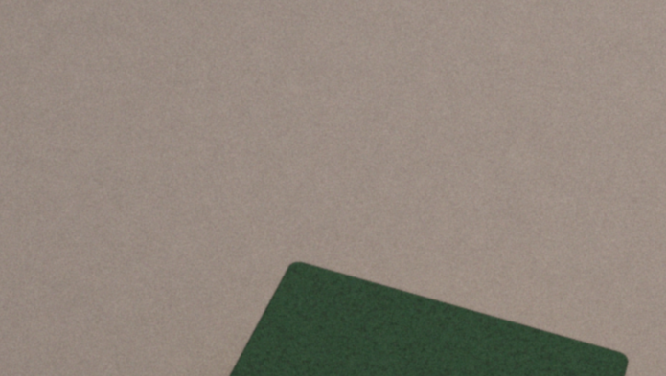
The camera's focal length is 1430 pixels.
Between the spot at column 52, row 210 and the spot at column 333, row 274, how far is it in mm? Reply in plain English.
From the spot at column 333, row 274 to the spot at column 52, row 210 it is 114 millimeters.
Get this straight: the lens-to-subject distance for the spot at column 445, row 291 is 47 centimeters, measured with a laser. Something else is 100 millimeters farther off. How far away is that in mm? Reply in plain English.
That comes to 570 millimeters.
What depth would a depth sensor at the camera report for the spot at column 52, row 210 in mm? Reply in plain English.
The spot at column 52, row 210 is at a depth of 494 millimeters.
